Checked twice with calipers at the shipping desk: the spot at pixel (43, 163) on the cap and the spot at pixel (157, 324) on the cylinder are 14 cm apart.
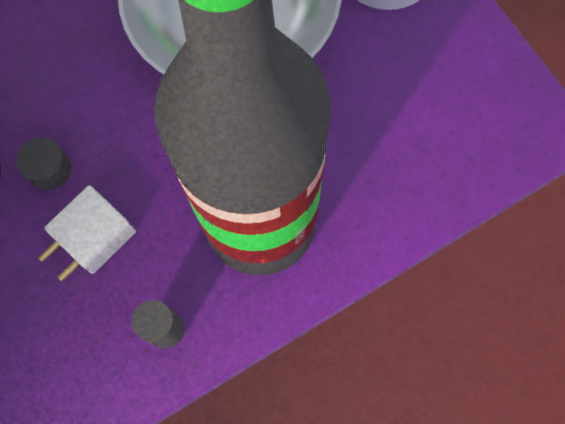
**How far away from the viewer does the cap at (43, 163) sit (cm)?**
45.9 cm

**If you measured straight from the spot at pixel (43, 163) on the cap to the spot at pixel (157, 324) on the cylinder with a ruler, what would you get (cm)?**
14 cm

